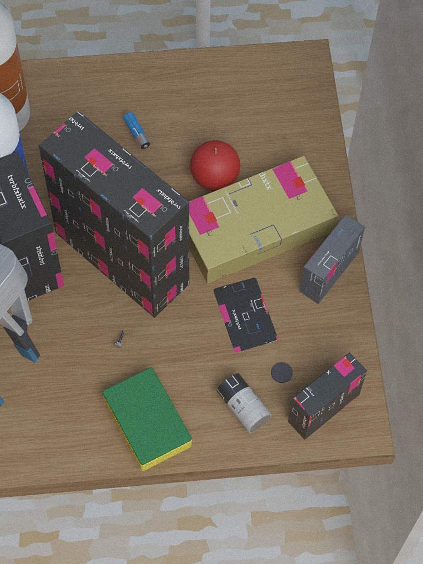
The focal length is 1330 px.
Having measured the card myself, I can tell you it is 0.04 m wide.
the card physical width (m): 0.04
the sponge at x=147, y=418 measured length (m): 0.08
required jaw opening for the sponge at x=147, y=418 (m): 0.05
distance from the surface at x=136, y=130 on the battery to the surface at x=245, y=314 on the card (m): 0.21
